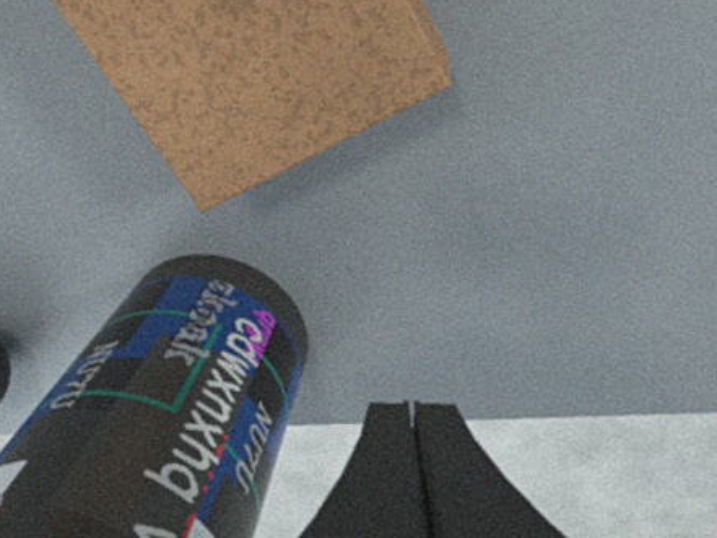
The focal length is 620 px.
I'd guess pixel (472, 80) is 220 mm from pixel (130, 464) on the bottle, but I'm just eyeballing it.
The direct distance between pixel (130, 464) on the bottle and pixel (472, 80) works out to 133 mm.
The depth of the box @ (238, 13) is 137 mm.
